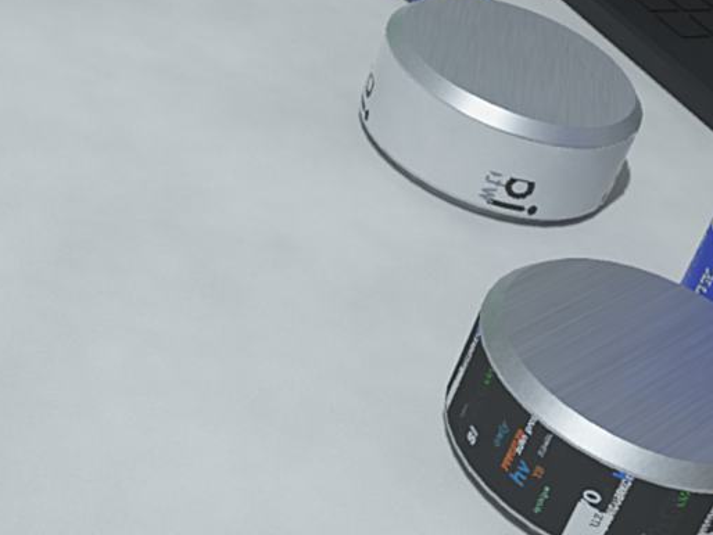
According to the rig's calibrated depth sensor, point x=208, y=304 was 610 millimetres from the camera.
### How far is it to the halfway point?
305 millimetres.

